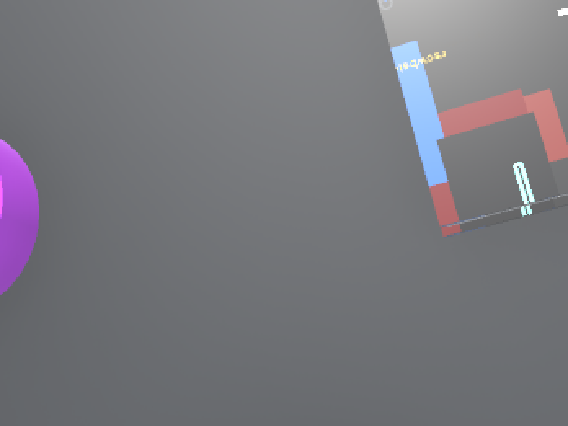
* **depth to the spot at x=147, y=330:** 225 millimetres
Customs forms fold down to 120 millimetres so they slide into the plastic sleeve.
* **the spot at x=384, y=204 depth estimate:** 219 millimetres
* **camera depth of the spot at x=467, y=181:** 201 millimetres
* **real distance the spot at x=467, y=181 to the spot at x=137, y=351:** 87 millimetres
